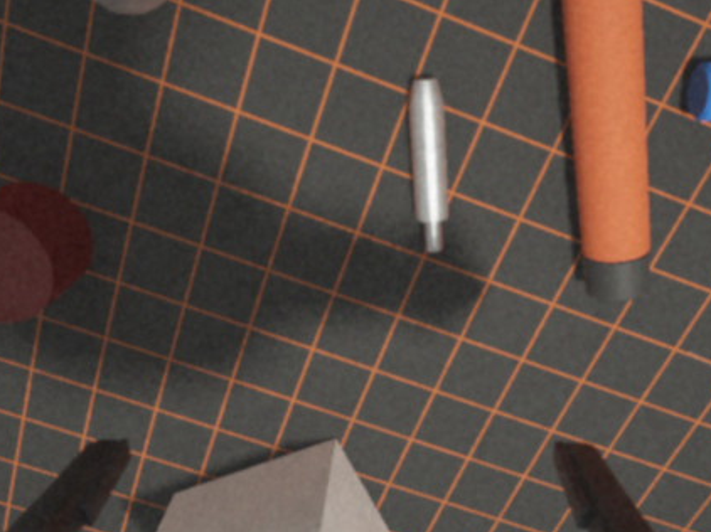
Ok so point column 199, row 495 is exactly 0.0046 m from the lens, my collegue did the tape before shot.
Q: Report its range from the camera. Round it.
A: About 0.24 m, going by the photo. Is 0.0046 m a typo?
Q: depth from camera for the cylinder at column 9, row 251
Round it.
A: 0.18 m
